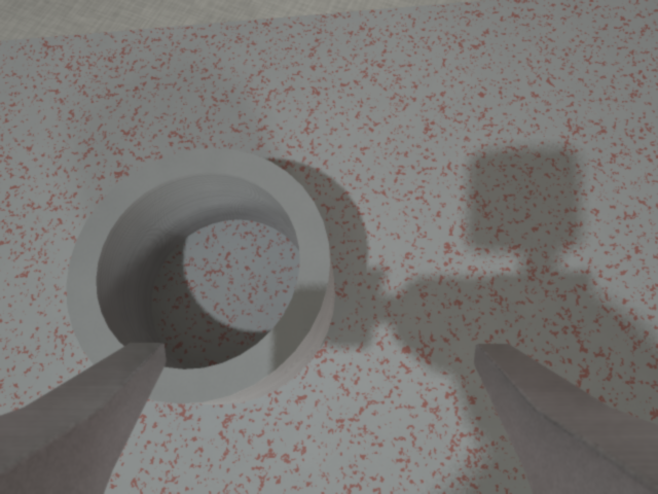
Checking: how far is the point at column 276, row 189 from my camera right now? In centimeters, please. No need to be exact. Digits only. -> 17
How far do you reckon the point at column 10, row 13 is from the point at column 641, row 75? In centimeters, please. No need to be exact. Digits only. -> 37
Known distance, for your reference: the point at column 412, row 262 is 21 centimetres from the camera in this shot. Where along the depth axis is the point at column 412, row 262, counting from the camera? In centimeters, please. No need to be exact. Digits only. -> 21
